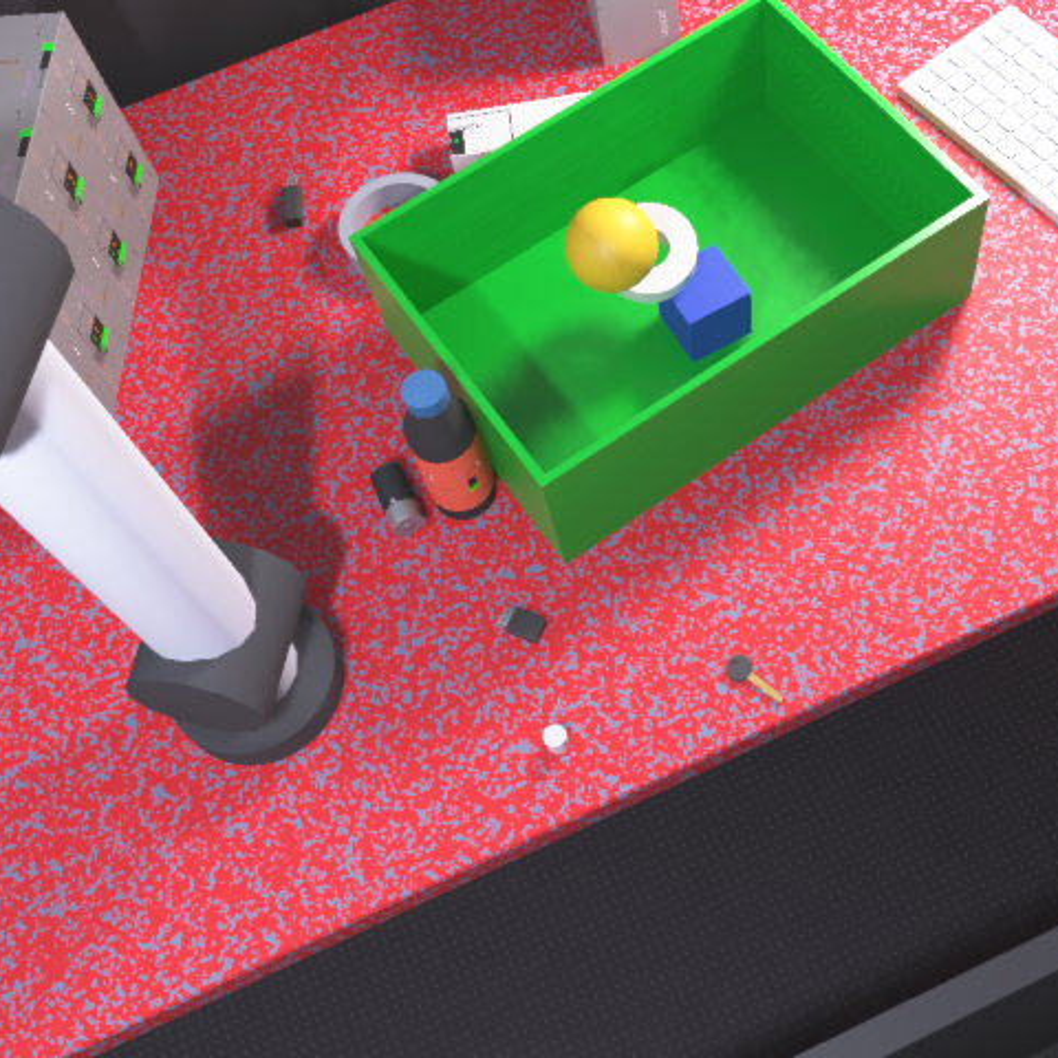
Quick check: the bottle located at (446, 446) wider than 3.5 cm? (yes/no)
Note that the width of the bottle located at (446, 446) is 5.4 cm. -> yes
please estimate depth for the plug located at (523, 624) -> 124.9 cm
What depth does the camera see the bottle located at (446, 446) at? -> 119.8 cm
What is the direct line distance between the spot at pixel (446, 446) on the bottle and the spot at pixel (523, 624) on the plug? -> 16.7 cm
